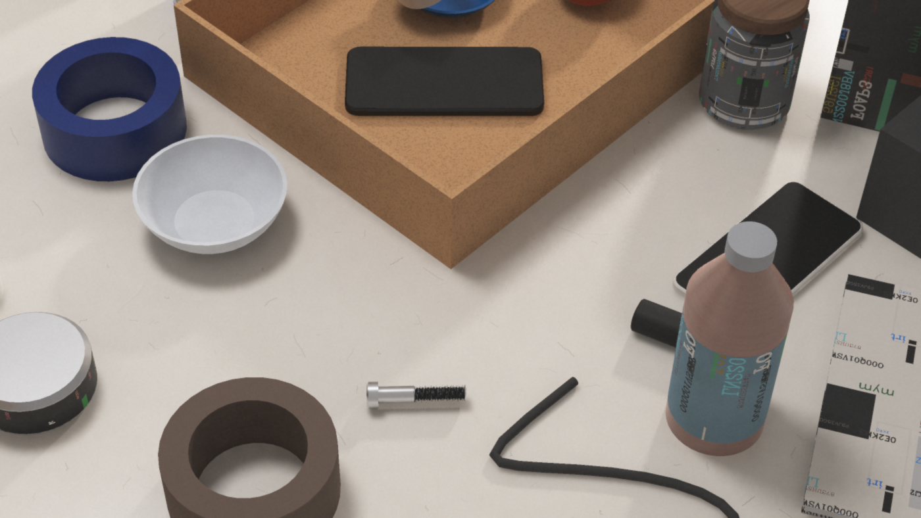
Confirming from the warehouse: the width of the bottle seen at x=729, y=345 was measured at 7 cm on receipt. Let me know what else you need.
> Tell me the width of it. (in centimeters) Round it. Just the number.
7
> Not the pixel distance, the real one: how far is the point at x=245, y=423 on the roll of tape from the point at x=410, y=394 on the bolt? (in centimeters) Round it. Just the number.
12
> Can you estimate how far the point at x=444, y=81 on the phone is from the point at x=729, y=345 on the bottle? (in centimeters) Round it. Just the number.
43
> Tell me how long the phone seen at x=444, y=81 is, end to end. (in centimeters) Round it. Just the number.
17
